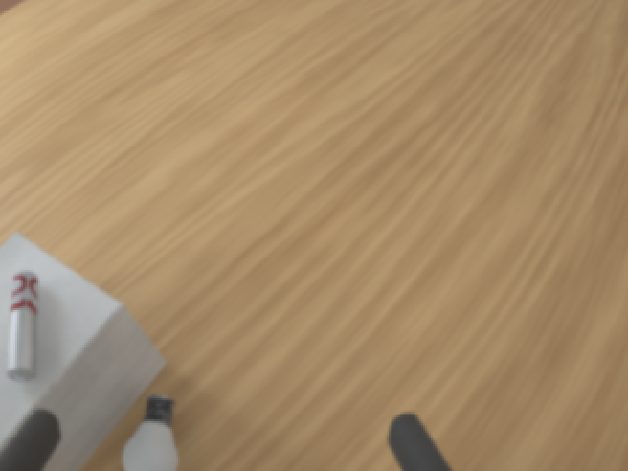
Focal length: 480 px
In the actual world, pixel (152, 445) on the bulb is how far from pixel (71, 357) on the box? 44 millimeters
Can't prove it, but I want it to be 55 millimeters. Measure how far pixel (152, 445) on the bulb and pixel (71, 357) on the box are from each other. 44 millimeters
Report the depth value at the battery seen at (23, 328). 146 millimeters
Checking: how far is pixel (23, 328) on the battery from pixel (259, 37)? 313 millimeters
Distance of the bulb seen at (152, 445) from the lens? 158 millimeters
